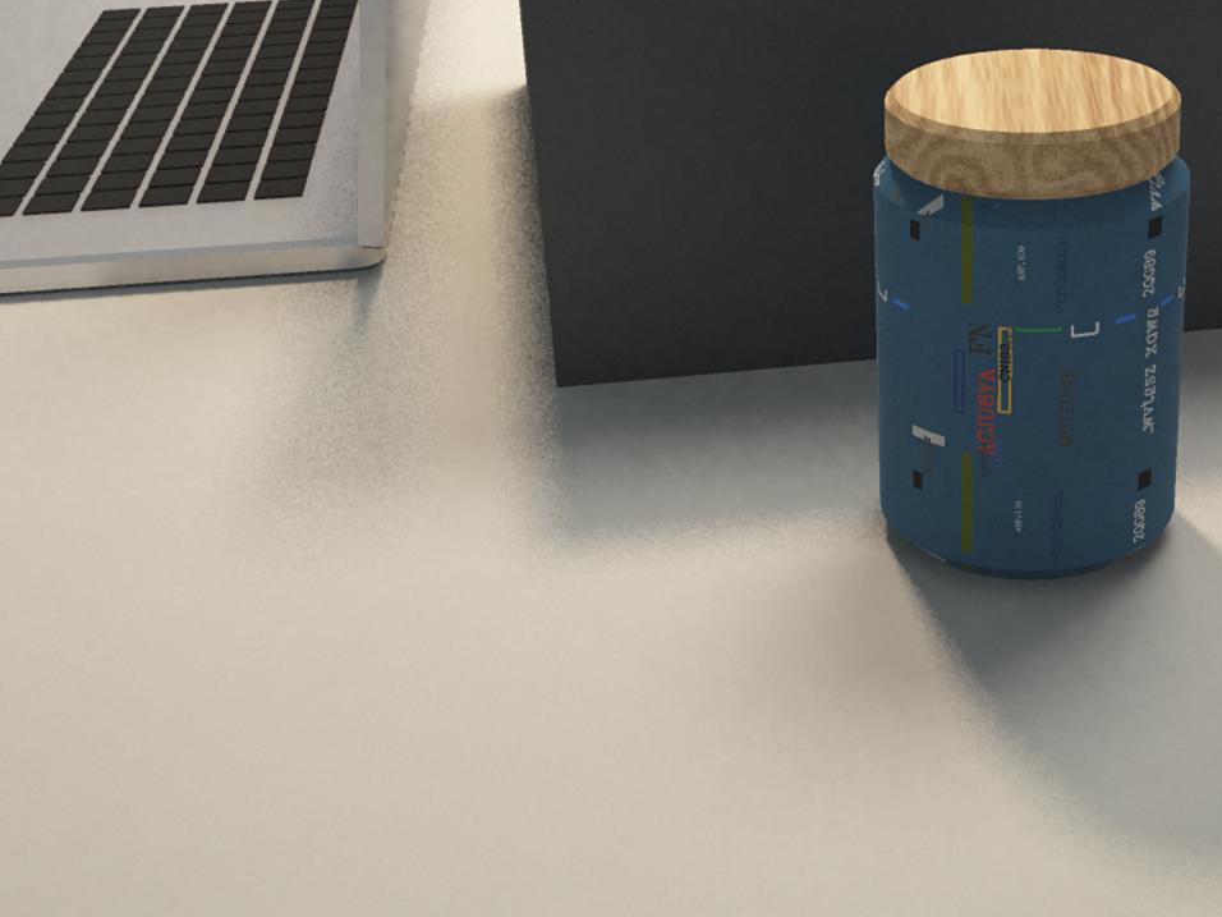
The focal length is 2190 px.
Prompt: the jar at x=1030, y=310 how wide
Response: 2.7 in.

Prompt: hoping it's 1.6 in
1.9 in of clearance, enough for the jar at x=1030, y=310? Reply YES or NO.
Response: NO.

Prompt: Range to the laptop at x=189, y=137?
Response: 31.3 in.

